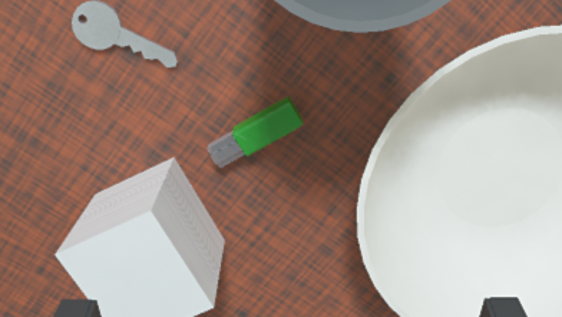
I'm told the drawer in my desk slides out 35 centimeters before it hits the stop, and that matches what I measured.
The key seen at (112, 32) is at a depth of 26 centimeters.
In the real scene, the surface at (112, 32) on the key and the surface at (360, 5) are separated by 14 centimeters, point to point.
